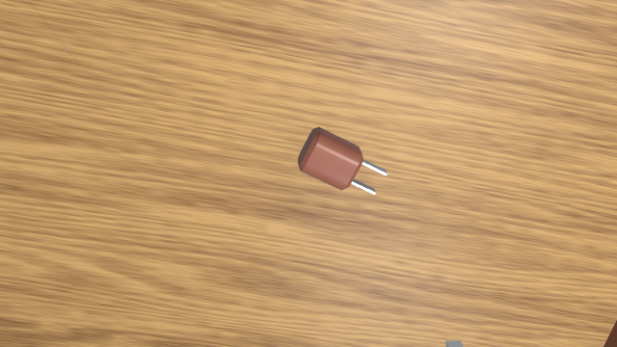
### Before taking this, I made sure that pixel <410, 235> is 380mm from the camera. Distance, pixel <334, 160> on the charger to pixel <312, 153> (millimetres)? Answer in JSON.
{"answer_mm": 15}

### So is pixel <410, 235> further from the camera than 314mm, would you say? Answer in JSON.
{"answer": true}

